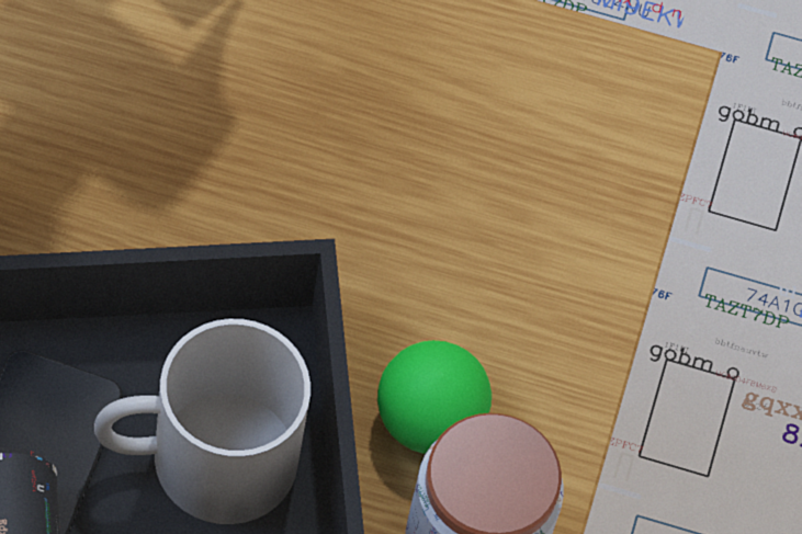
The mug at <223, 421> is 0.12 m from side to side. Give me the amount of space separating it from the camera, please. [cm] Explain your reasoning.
Actual size ≈ 12.0 cm (given)
Edge pixels: (163, 367), (295, 474)
Size in the image = √((295 − 163)² + (474 − 367)²) = 170 px
Focal length ≈ 3900 px
Depth = focal length × actual size ÷ size in the image = 3900 × 12.0 ÷ 170 = 275.3 cm
